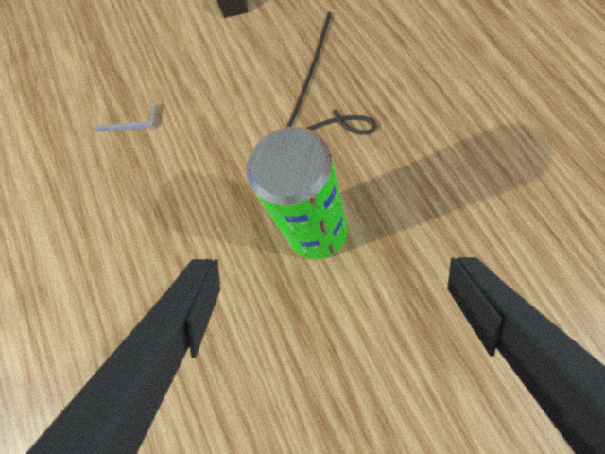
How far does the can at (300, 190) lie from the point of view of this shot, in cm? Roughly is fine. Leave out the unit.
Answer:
26
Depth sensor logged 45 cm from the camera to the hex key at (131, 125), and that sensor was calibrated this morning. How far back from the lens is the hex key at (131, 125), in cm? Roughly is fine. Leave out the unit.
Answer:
45
